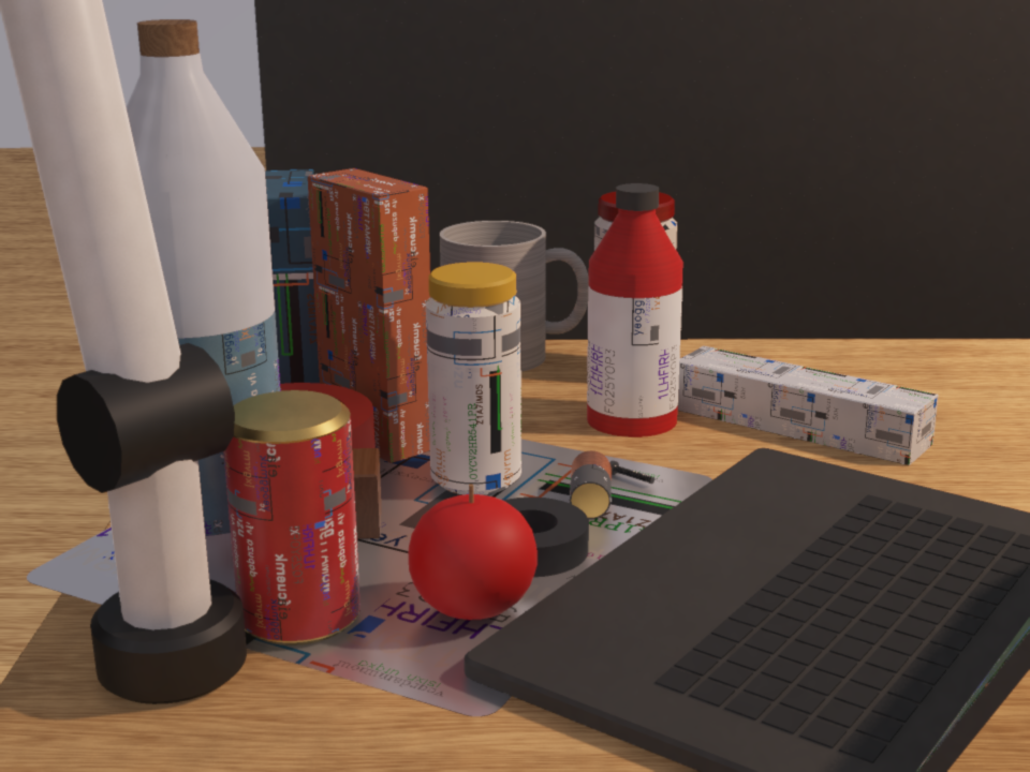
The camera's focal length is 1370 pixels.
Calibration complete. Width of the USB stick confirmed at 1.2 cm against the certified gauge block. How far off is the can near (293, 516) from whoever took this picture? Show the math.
Actual size ~ 6.4 cm
Edges: (230, 521), (354, 514)
Size in pixels = sqrt((354 - 230)**2 + (521 - 514)**2) = 124 px
Distance from the camera = focal length * actual size / size in pixels = 1370 * 6.4 / 124 = 70.7 cm
